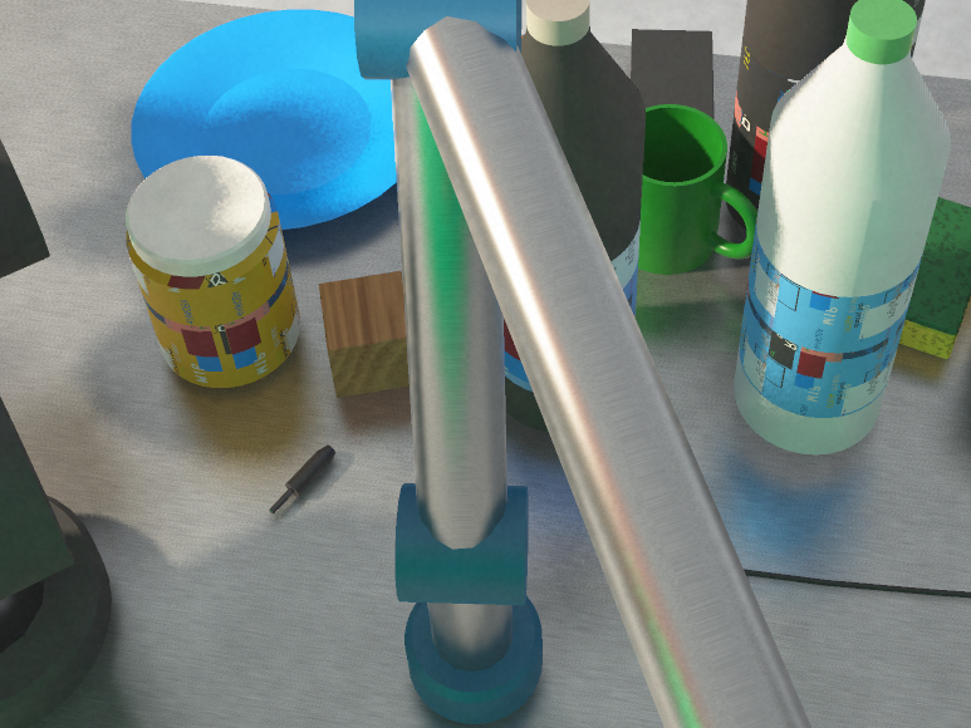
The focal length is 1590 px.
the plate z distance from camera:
1.131 metres
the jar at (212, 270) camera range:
0.896 metres
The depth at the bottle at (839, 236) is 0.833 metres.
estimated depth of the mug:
1.037 metres
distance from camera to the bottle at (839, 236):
0.833 metres
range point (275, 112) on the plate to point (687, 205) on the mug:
0.34 metres
